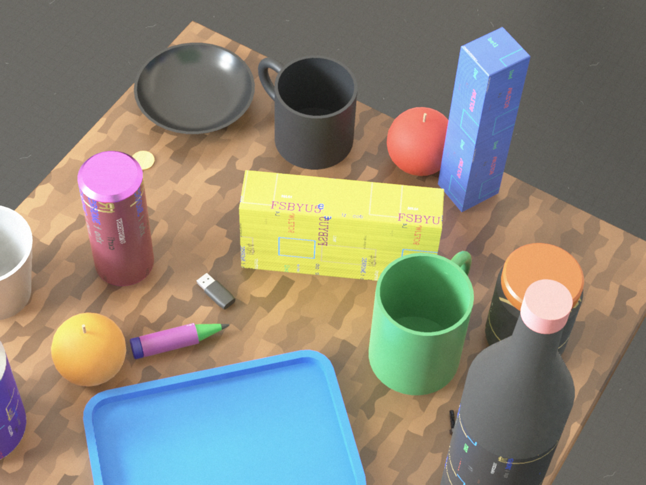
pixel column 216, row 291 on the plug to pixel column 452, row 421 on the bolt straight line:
24cm
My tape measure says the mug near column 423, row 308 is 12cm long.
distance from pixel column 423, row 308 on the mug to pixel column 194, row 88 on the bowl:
33cm
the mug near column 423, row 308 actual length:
12cm
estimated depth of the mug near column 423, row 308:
112cm
